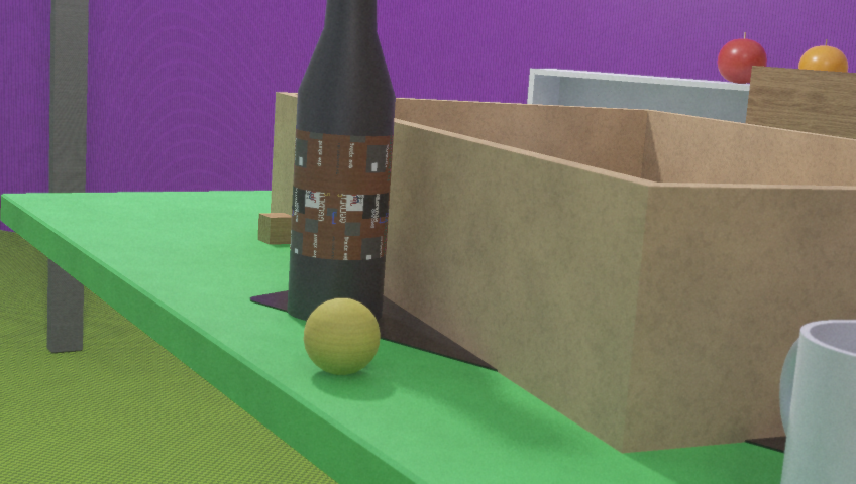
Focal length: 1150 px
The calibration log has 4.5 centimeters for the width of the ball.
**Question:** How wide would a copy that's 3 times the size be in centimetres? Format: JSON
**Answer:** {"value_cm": 13.5}

